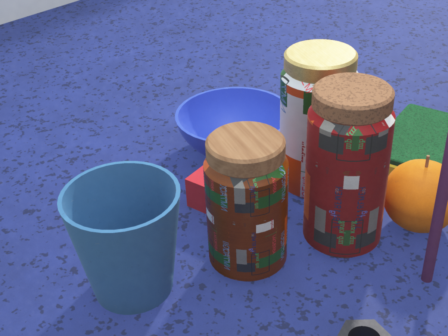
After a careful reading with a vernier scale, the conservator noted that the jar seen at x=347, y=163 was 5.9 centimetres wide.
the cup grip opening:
7.2 centimetres
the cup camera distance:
40 centimetres
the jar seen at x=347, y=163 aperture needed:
5.9 centimetres
